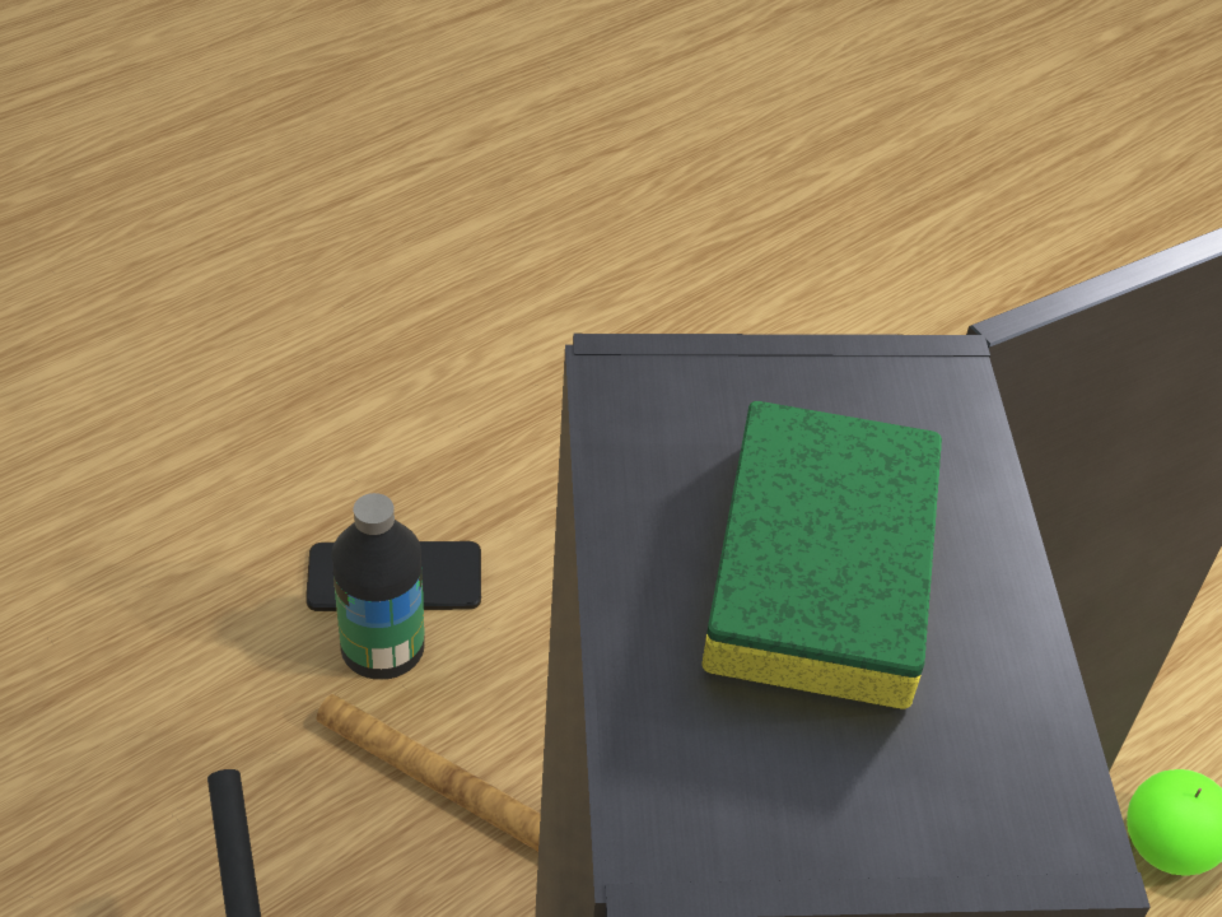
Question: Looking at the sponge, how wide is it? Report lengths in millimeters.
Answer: About 72 millimeters

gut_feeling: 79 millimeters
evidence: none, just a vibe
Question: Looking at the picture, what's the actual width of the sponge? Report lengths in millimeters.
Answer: About 72 millimeters

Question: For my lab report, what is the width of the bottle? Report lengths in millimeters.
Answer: About 66 millimeters

